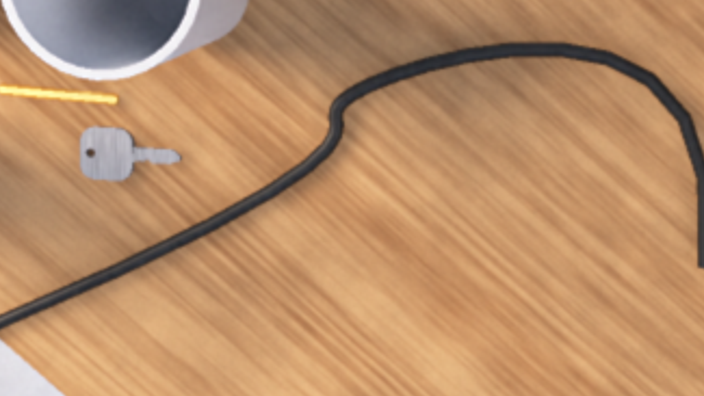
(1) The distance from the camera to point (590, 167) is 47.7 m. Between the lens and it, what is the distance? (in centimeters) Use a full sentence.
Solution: Roughly 47.7 cm. The 47.7 m figure must have the wrong number or unit.
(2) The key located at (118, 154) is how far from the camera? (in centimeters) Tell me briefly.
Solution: The key located at (118, 154) sits about 50.3 cm away.
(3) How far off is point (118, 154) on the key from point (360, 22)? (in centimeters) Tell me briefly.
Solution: My estimate is 12 cm.
